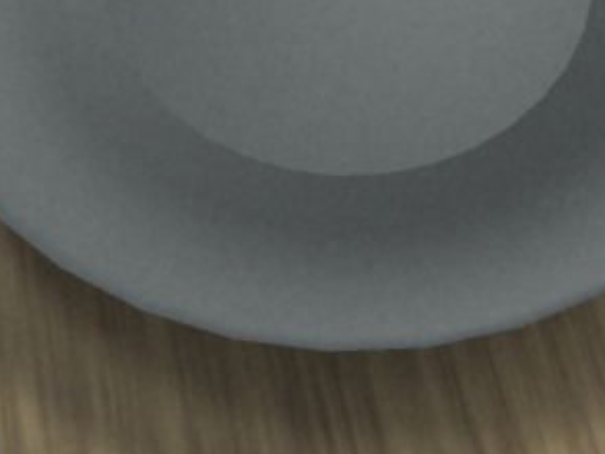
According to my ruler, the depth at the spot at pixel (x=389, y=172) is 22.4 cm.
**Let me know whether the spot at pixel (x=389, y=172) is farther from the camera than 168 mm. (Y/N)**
Y.

